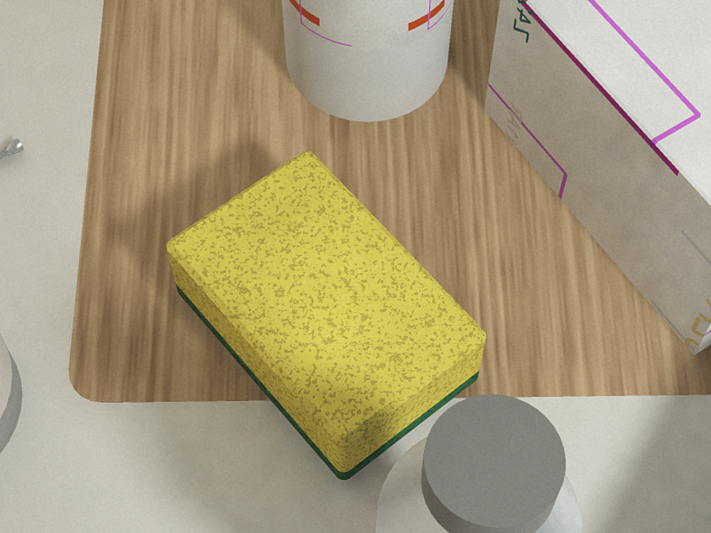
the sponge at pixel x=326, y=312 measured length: 93 millimetres.
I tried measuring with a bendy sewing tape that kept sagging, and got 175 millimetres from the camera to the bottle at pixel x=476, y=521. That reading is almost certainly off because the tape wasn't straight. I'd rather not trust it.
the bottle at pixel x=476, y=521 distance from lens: 273 millimetres.
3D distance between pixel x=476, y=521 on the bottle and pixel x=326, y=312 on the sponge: 144 millimetres.
